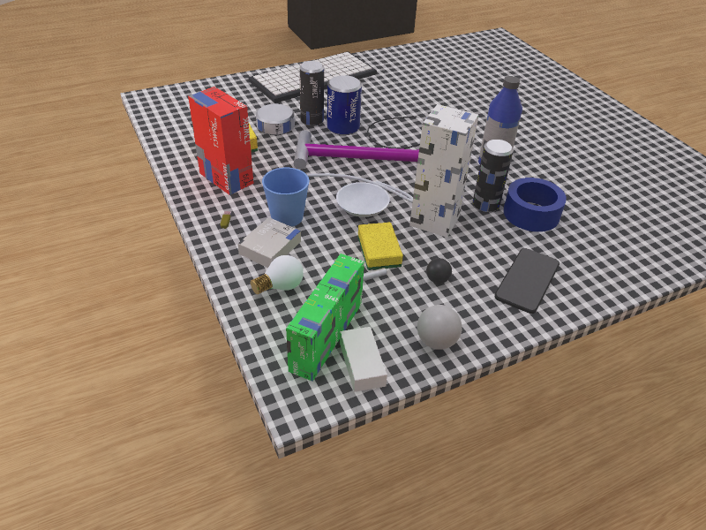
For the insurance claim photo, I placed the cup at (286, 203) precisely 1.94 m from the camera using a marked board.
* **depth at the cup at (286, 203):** 1.94 m.
